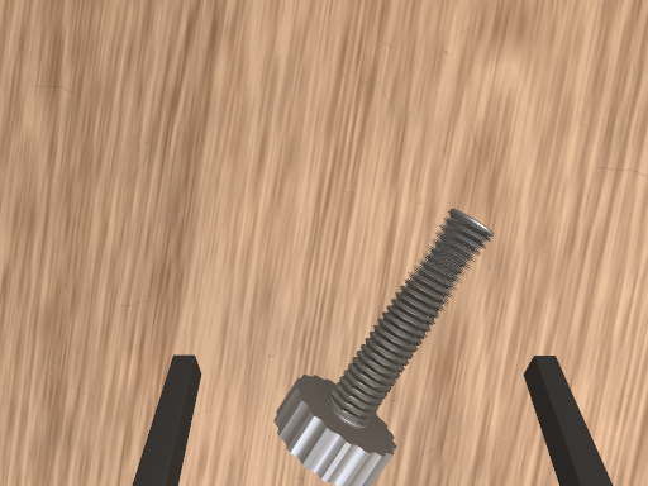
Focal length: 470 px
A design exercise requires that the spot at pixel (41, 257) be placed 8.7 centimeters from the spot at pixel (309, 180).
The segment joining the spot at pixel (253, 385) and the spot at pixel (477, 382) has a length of 10.2 centimeters.
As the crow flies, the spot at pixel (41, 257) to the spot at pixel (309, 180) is 13.8 centimeters.
